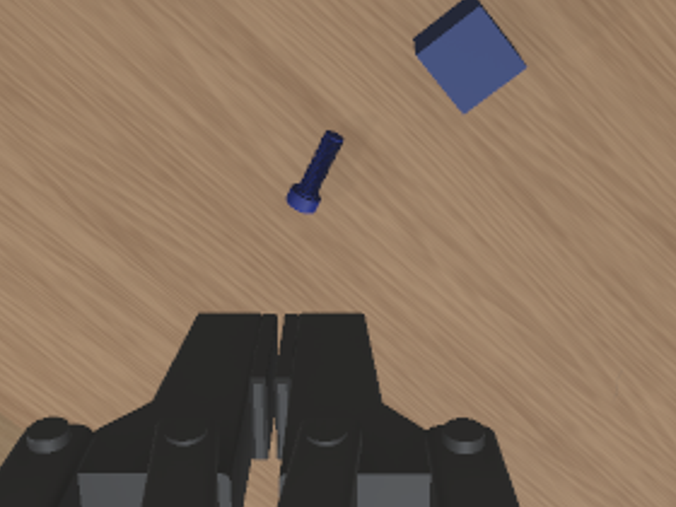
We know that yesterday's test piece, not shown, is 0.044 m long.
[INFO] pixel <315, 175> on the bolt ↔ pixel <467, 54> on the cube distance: 0.073 m
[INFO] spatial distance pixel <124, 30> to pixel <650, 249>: 0.213 m
